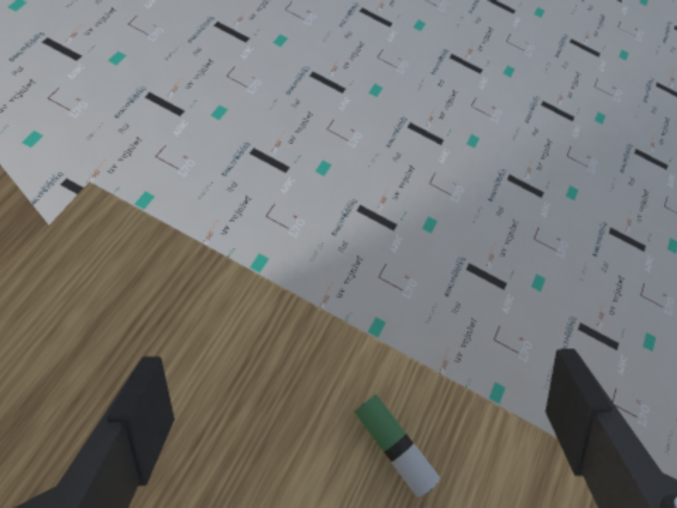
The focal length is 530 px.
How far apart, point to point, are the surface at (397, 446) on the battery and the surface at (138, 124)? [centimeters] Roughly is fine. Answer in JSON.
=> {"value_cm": 100}
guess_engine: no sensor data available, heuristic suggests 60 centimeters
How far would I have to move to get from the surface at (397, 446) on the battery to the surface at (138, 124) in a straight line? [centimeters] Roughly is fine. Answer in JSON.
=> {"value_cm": 100}
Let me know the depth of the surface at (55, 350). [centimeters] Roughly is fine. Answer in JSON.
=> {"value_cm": 26}
